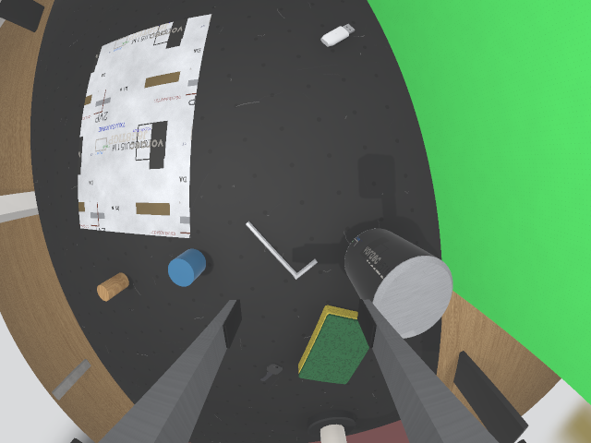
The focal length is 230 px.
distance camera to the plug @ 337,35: 21 cm
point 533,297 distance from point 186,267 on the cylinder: 69 cm
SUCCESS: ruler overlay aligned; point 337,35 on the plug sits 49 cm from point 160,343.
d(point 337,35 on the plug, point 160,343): 49 cm
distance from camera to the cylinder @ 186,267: 22 cm
